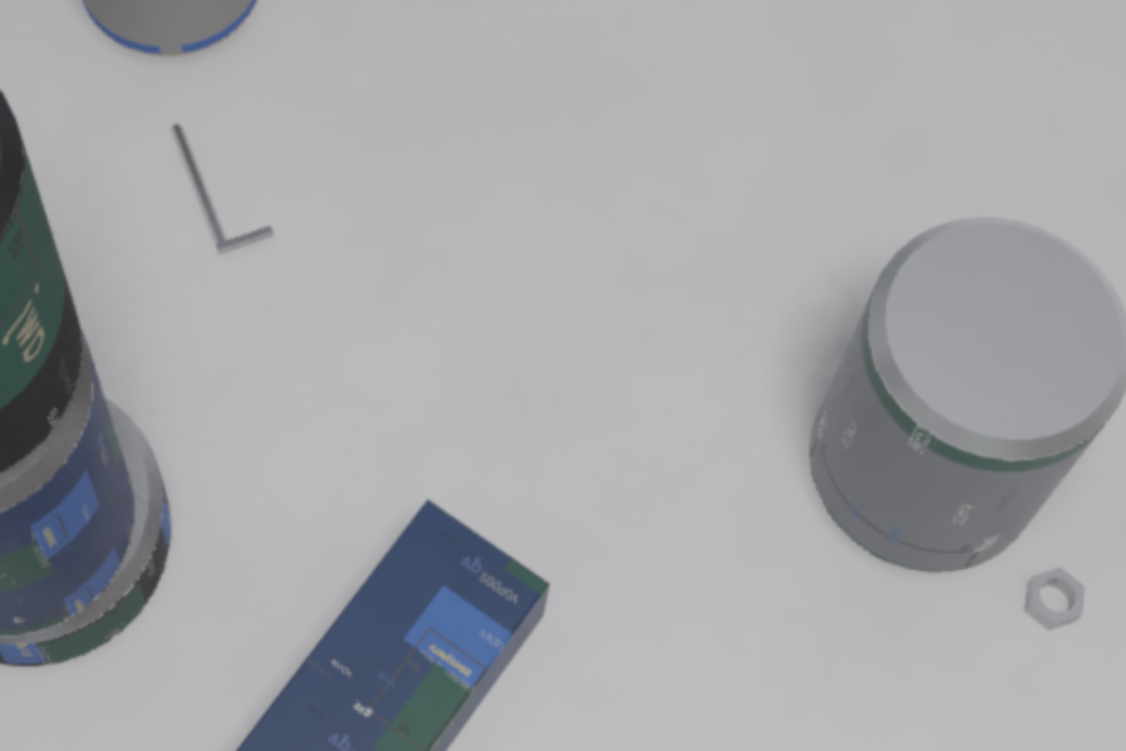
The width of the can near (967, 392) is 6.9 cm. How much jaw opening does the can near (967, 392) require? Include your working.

Physical size ~ 6.9 cm (given)
Answer: 6.9 cm
